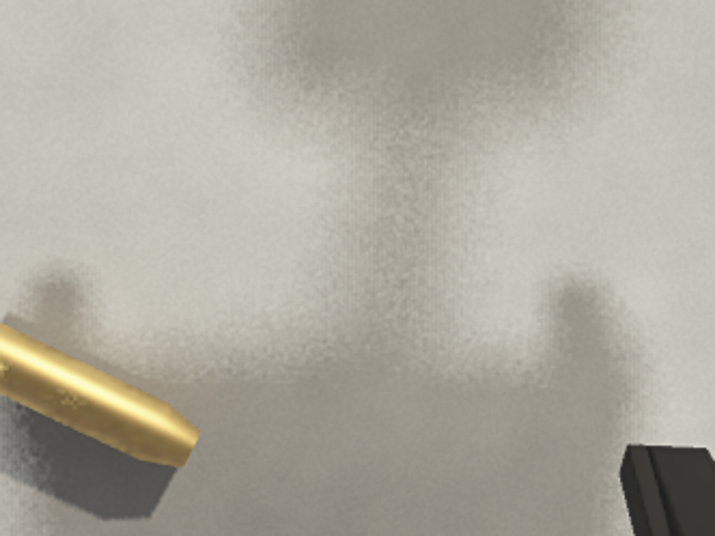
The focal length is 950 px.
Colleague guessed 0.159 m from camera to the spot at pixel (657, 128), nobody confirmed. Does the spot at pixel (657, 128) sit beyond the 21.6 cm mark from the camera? No.
